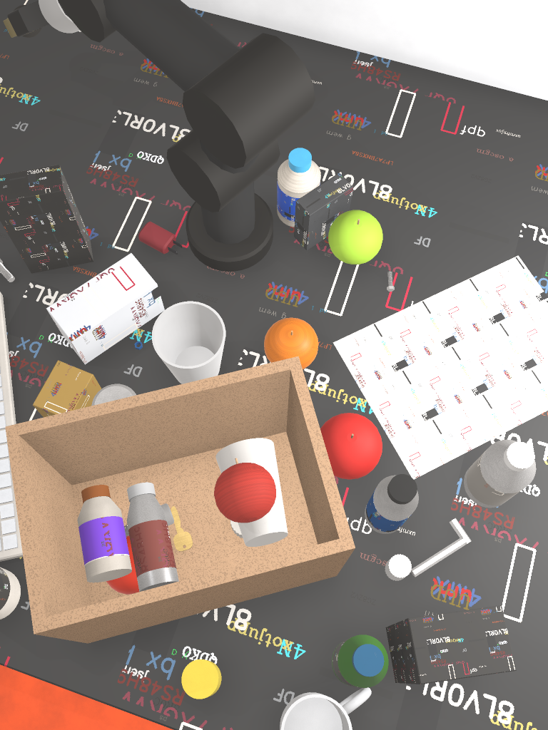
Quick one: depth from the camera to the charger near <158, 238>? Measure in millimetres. 1072
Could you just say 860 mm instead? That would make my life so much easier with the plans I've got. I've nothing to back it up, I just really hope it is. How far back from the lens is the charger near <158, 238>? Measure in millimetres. 1072
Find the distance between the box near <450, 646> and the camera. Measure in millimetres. 745
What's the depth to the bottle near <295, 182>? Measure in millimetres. 1017
